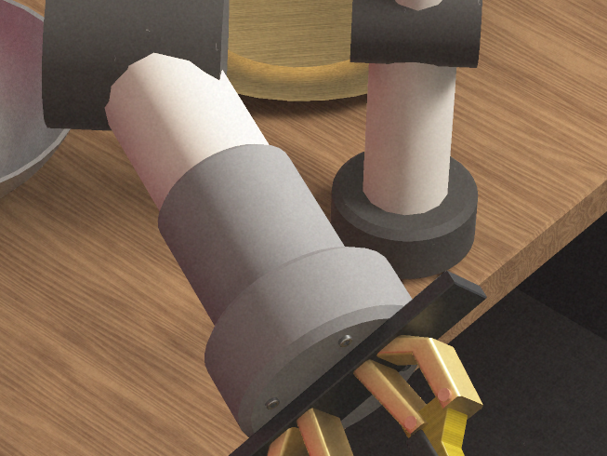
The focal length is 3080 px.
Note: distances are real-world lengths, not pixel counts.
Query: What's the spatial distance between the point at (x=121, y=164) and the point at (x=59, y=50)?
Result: 0.593 metres
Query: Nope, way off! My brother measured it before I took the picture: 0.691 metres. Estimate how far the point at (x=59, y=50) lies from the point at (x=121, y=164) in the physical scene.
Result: 0.691 metres
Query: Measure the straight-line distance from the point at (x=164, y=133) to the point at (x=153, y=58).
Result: 0.036 metres
